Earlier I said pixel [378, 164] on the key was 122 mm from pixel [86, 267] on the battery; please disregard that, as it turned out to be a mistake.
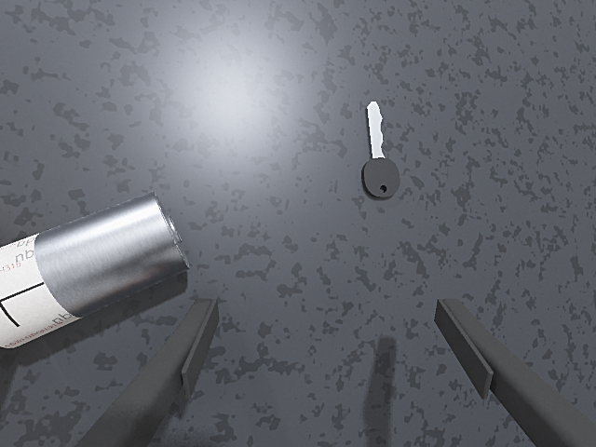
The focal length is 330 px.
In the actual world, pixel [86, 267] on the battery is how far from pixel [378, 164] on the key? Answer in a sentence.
A string stretched from pixel [86, 267] on the battery to pixel [378, 164] on the key would measure 136 mm.
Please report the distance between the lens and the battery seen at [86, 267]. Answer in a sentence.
Measured from the camera, the battery seen at [86, 267] is 105 mm away.
